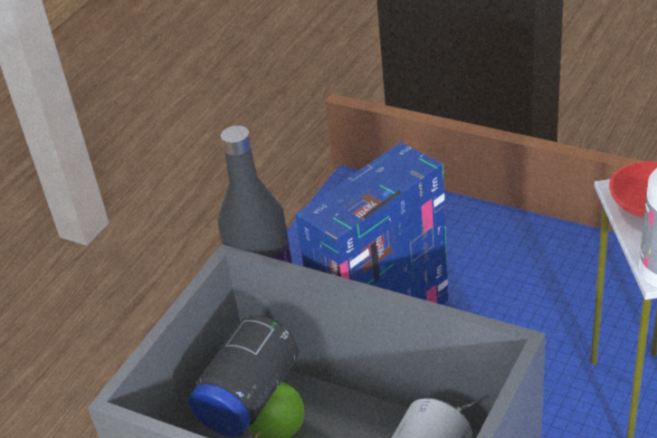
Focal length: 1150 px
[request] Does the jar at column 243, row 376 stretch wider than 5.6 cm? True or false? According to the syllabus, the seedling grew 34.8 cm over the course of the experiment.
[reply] true
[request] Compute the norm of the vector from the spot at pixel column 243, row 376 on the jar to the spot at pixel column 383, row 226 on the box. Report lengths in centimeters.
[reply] 22.9
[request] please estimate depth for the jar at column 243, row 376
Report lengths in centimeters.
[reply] 119.6
